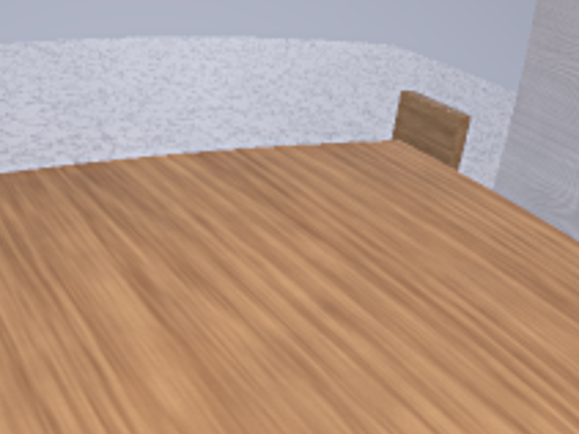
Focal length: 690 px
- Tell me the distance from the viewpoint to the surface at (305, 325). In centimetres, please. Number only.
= 27.4
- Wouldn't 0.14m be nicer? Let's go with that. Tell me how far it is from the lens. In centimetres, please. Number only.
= 27.4
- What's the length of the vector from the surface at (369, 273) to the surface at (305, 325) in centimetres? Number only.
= 6.3
